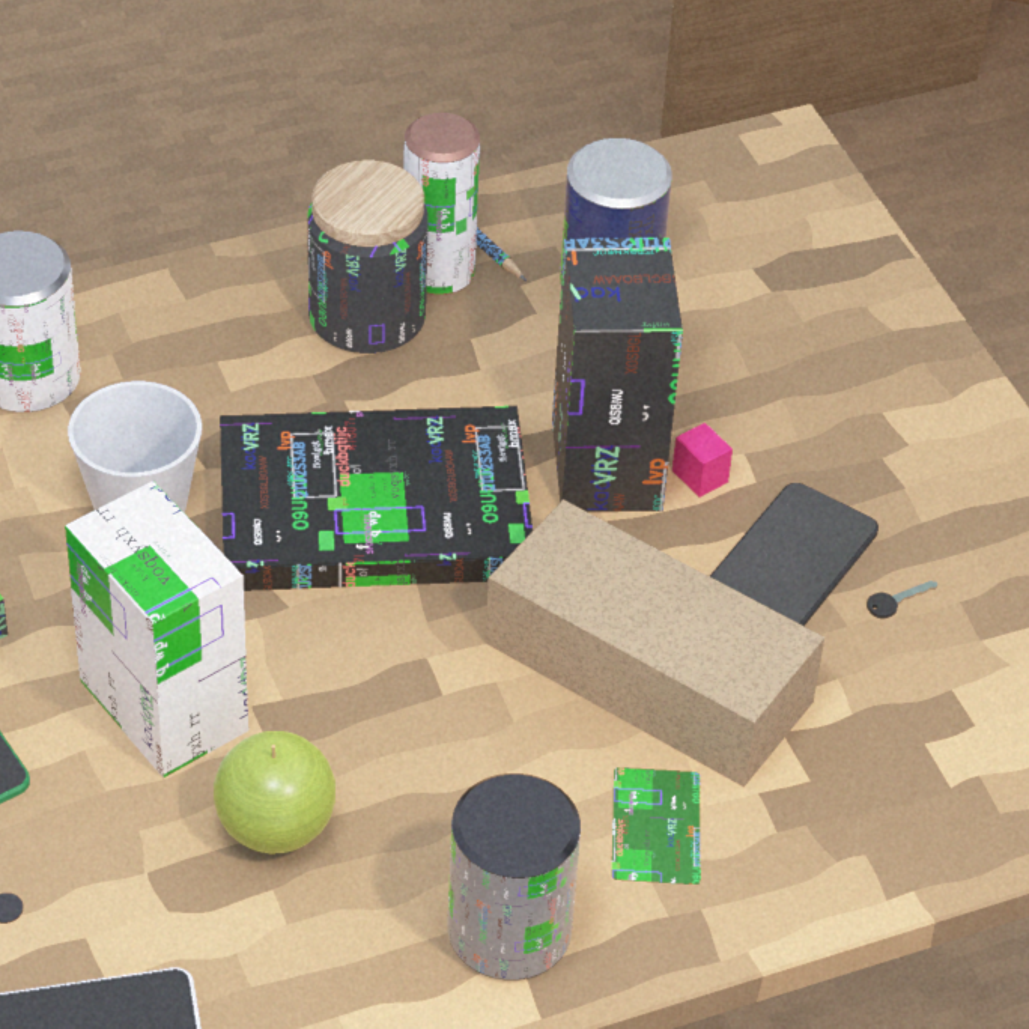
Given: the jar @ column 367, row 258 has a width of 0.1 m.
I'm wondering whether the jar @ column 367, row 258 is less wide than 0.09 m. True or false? false
